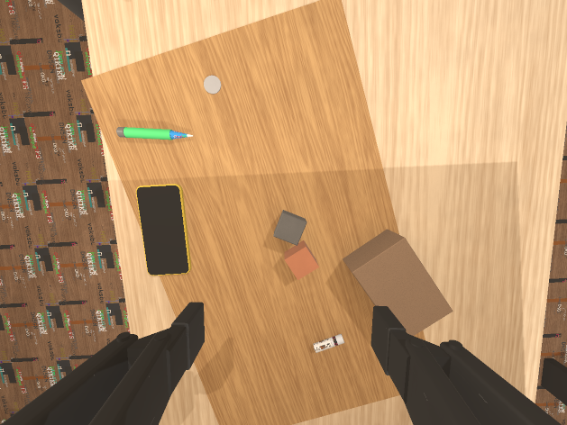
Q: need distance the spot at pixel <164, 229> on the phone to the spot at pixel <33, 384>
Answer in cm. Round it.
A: roughly 189 centimetres
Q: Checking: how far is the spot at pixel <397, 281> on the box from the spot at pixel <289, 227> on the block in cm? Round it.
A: roughly 17 centimetres
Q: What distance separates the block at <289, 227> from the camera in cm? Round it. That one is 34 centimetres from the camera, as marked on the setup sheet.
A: 34 centimetres
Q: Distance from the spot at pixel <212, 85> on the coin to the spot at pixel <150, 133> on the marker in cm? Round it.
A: roughly 11 centimetres
